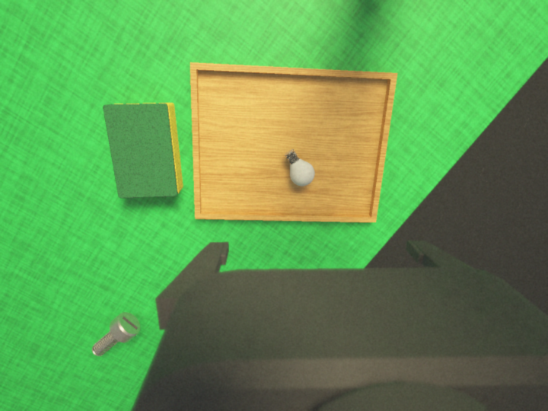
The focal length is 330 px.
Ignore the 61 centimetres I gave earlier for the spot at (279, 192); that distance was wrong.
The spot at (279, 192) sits 44 centimetres from the camera.
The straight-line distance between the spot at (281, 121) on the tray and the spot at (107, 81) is 21 centimetres.
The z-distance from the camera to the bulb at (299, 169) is 40 centimetres.
